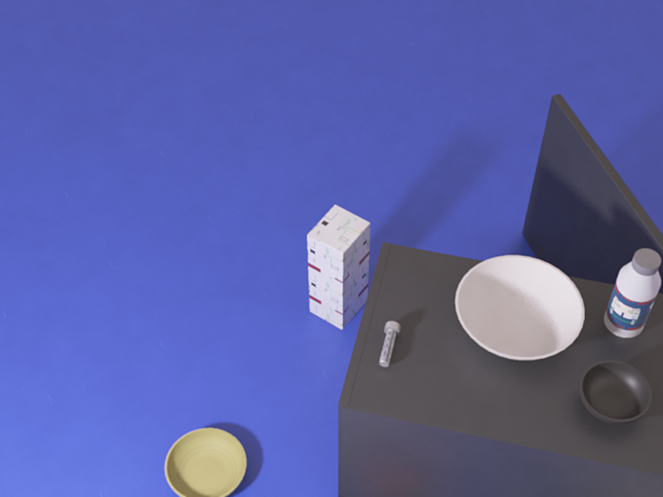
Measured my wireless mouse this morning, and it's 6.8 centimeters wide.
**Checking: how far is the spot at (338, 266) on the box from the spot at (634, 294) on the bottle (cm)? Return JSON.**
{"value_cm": 47.9}

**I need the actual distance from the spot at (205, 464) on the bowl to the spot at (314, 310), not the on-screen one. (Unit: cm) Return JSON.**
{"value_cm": 31}

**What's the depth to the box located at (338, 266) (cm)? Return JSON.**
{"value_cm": 152.3}

